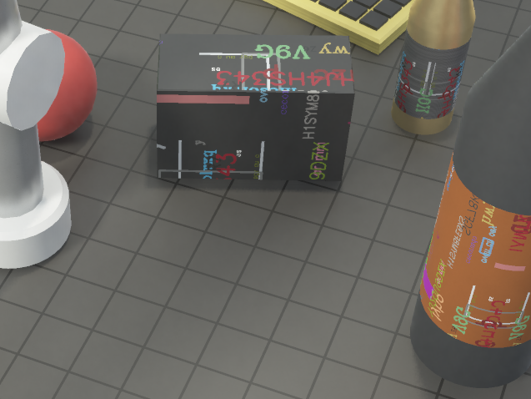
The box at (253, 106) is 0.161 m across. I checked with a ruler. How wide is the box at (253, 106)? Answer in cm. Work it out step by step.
Real span ≈ 16.1 cm, as given
So the width is 16.1 cm.
